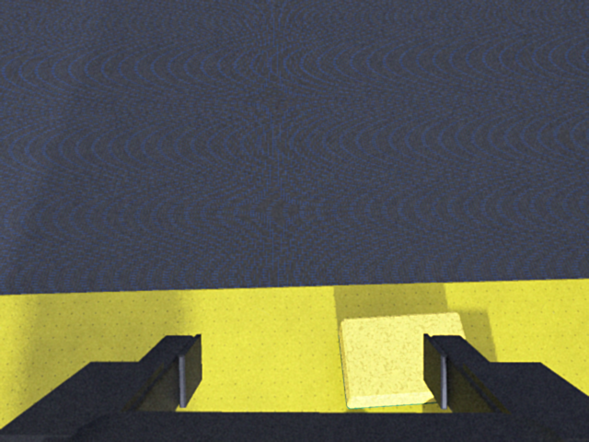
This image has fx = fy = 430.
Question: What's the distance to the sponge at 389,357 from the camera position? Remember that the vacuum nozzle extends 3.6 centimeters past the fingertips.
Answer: 32.4 centimeters

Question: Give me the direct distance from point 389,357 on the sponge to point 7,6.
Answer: 270.2 centimeters

